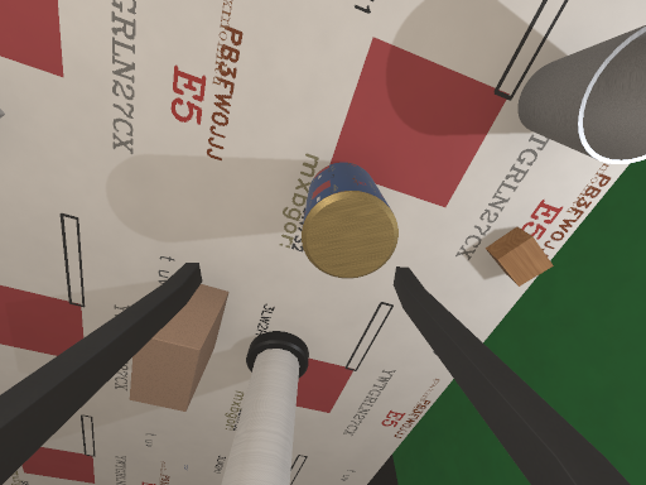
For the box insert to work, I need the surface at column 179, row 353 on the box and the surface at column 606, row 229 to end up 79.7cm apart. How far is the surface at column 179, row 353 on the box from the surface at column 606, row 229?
About 71.7cm.
